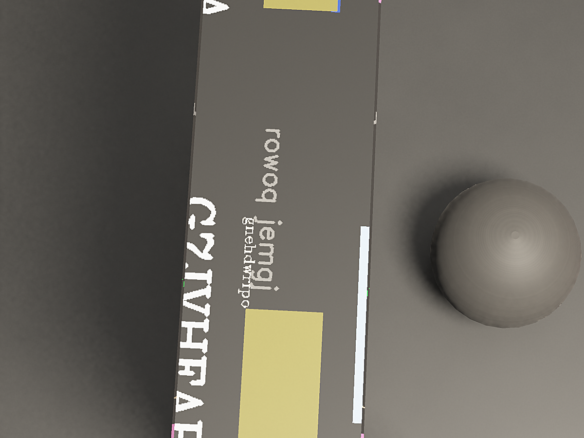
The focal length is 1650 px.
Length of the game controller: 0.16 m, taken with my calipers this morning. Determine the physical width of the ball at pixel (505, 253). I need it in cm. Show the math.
Distance ~ 72.3 cm
Edge pixels: (436, 225), (575, 281)
Size in pixels = sqrt((575 - 436)**2 + (281 - 225)**2) = 150 px
Actual size = distance * size in pixels / focal length = 72.3 * 150 / 1650 = 6.6 cm
